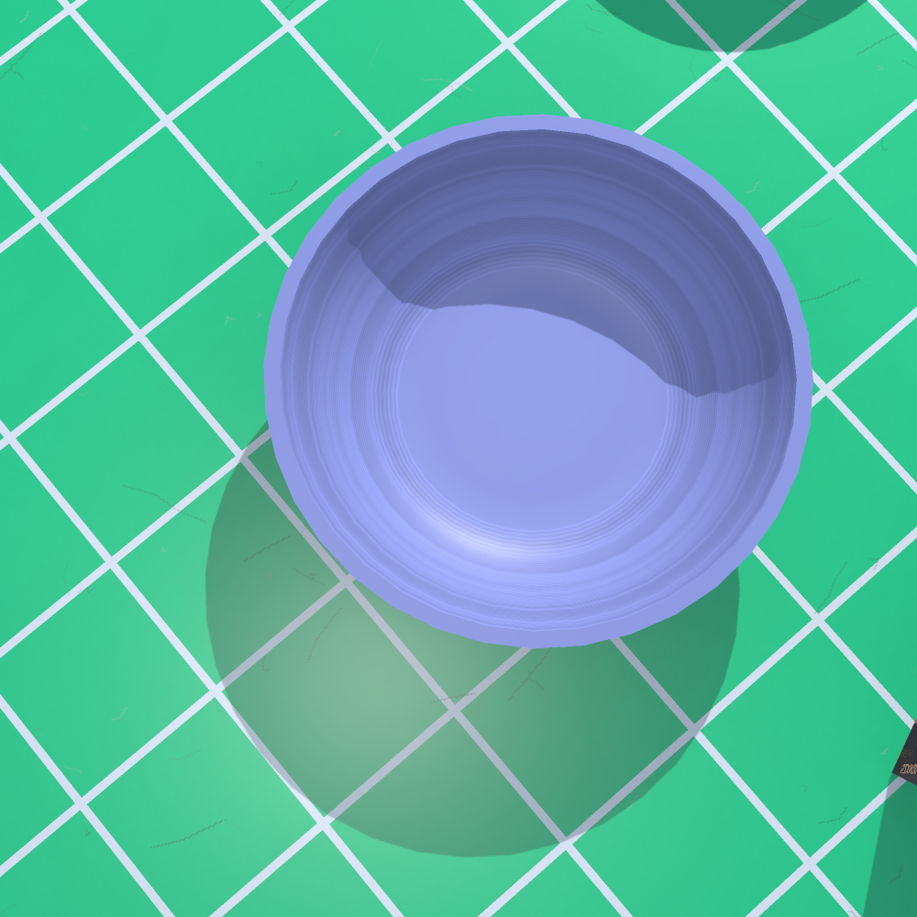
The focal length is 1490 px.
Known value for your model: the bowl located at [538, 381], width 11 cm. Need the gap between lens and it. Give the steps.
Real size ~ 11.0 cm, as given
Edge pixels: (346, 189), (729, 572)
Size in pixels = sqrt((729 - 346)**2 + (572 - 189)**2) = 542 px
Distance from the camera = focal length * real size / size in pixels = 1490 * 11.0 / 542 = 30.2 cm
